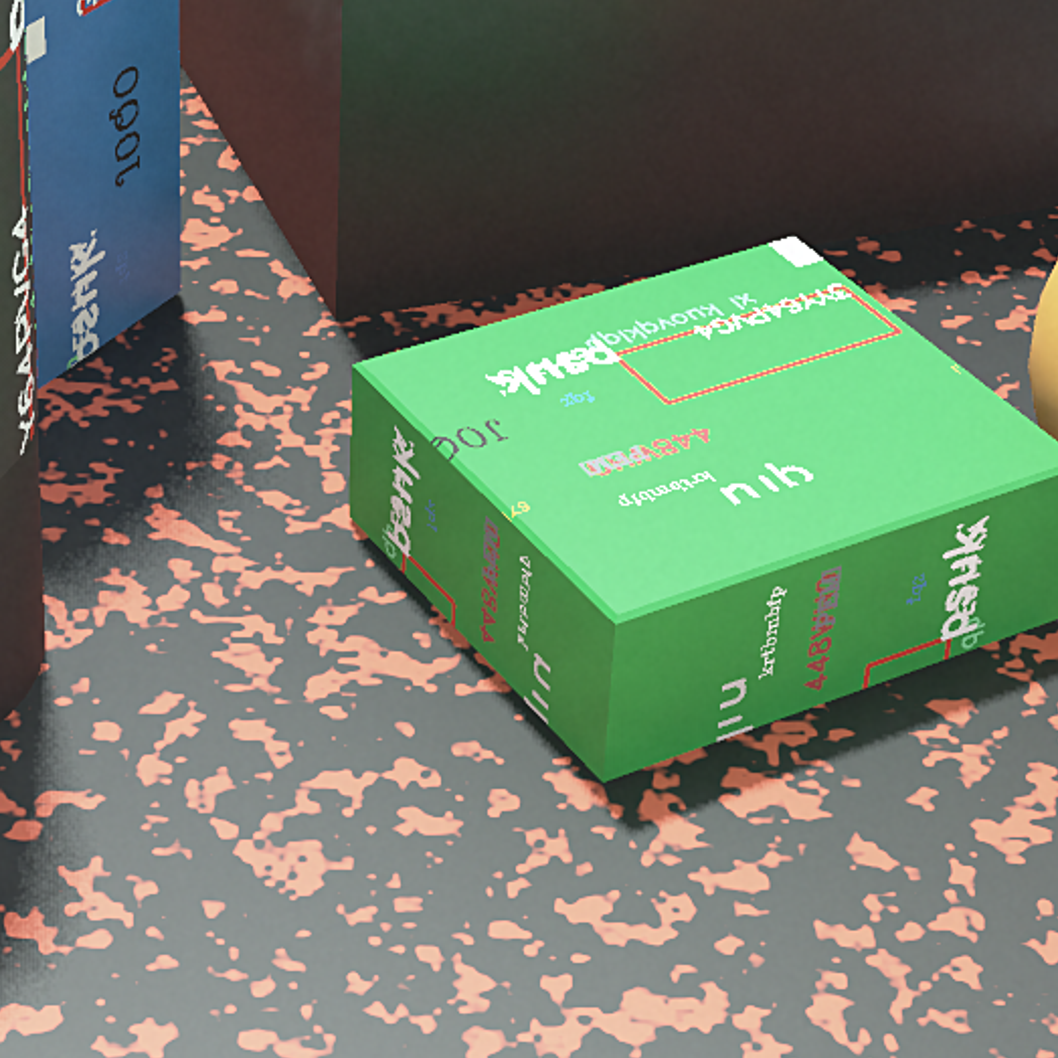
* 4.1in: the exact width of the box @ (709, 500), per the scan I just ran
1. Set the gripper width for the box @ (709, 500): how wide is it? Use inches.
That's given as 4.1in.
